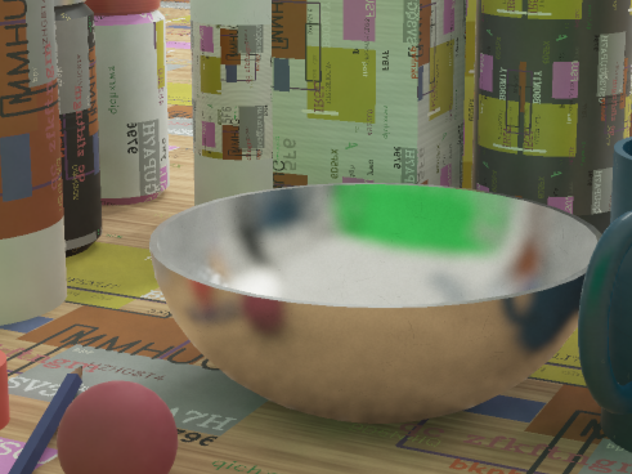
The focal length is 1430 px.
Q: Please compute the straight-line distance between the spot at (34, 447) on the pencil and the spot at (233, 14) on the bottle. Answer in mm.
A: 336
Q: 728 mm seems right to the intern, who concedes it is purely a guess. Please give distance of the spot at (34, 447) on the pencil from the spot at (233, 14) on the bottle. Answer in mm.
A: 336
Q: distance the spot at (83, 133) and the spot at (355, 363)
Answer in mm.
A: 301
